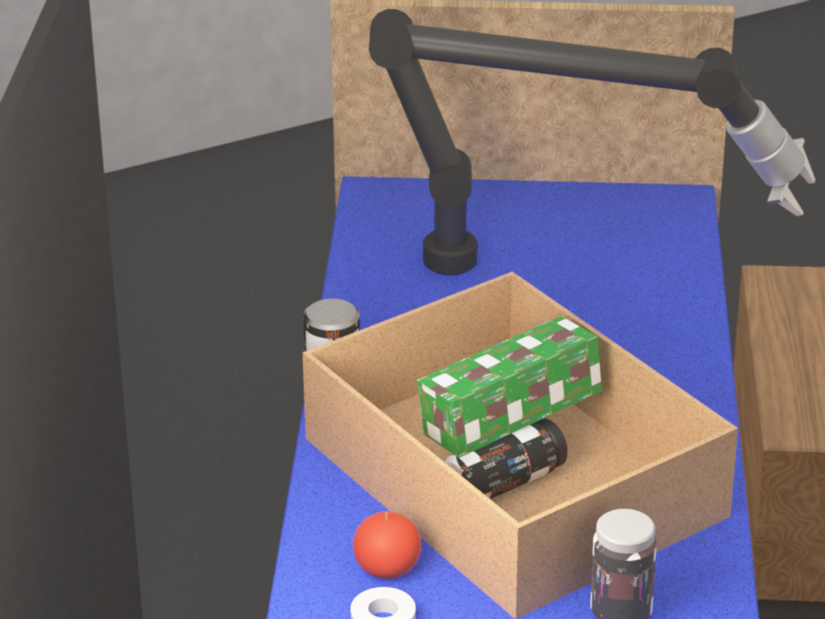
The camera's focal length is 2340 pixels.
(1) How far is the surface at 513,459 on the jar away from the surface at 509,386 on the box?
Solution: 0.08 m
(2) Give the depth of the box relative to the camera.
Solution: 2.58 m
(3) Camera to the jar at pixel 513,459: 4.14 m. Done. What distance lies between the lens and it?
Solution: 4.14 m
